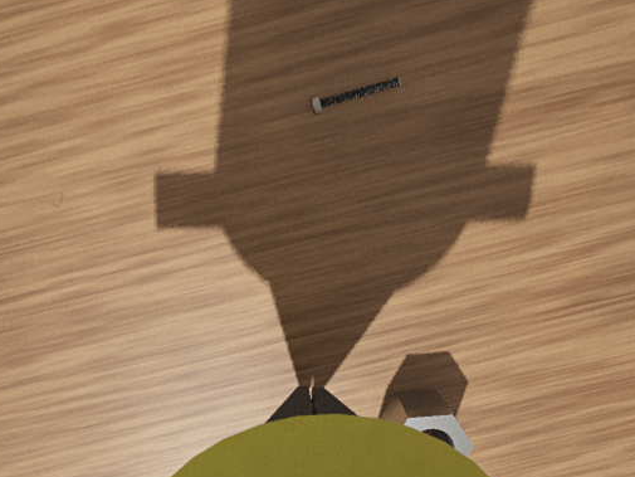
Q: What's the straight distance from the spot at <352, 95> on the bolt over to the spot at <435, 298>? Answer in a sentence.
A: The segment joining the spot at <352, 95> on the bolt and the spot at <435, 298> has a length of 74 millimeters.
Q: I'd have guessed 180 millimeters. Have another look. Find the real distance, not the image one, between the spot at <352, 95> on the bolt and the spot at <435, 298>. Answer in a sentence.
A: The segment joining the spot at <352, 95> on the bolt and the spot at <435, 298> has a length of 74 millimeters.
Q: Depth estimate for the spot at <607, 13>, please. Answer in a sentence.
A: The range from the camera to the spot at <607, 13> is 124 millimeters.
